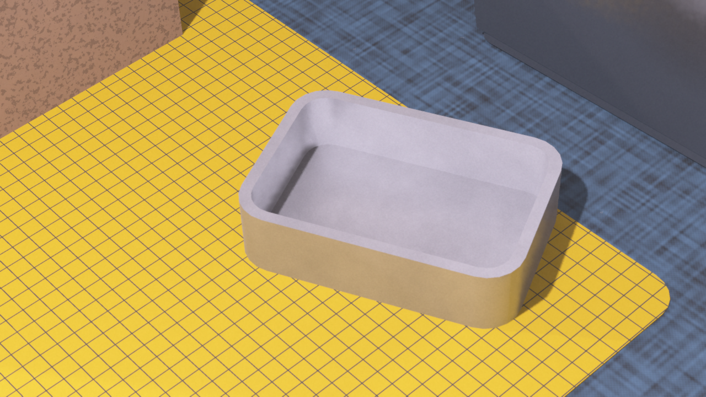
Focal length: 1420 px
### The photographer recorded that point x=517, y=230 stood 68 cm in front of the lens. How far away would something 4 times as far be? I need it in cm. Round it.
272 cm

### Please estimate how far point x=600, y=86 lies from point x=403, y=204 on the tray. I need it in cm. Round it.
13 cm

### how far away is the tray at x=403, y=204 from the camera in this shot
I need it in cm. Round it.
69 cm

